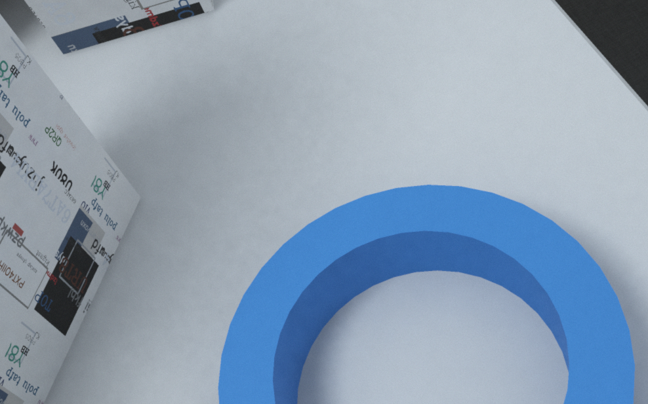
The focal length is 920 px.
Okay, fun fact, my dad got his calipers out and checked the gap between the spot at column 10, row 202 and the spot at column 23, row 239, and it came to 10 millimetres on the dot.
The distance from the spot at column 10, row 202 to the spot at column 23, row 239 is 10 millimetres.
